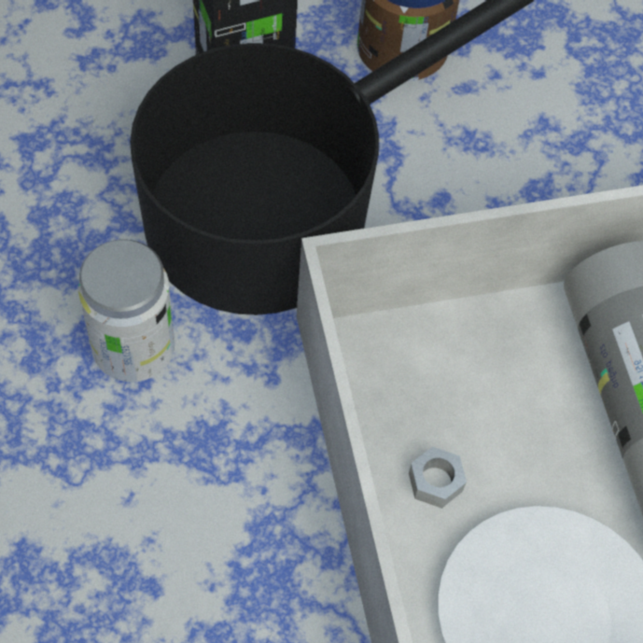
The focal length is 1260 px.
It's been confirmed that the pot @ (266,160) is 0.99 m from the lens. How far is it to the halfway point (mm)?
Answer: 495 mm.
